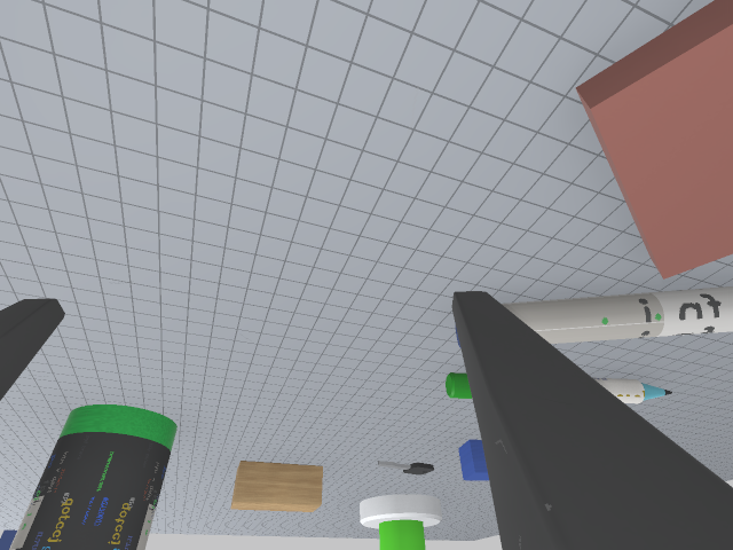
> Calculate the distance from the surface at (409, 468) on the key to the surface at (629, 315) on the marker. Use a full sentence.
The surface at (409, 468) on the key and the surface at (629, 315) on the marker are 24.3 centimetres apart.
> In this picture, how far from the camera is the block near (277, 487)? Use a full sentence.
Seen from the camera, the block near (277, 487) lies at a depth of 31.1 centimetres.
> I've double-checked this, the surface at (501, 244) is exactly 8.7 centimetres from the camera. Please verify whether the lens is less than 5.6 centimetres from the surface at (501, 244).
no
